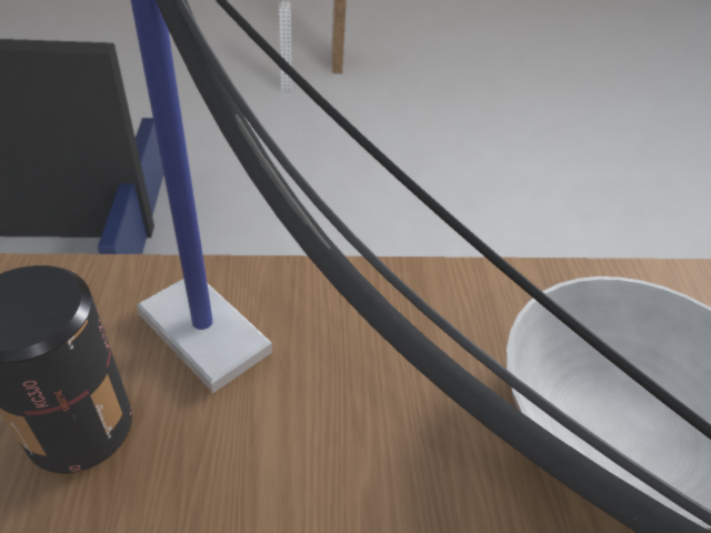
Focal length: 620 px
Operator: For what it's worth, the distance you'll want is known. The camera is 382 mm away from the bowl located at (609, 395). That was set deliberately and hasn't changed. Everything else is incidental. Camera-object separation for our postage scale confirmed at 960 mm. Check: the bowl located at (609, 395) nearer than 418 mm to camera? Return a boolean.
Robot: true
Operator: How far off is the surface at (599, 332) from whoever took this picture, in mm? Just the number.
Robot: 398
